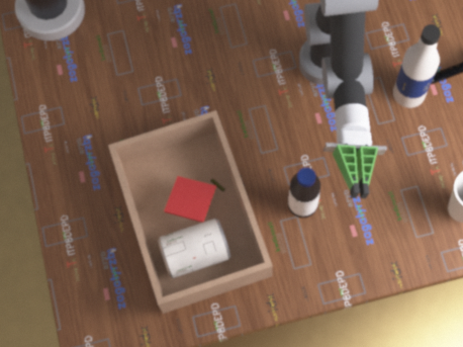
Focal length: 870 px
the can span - 0.4 ft
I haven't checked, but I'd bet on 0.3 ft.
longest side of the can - 0.4 ft
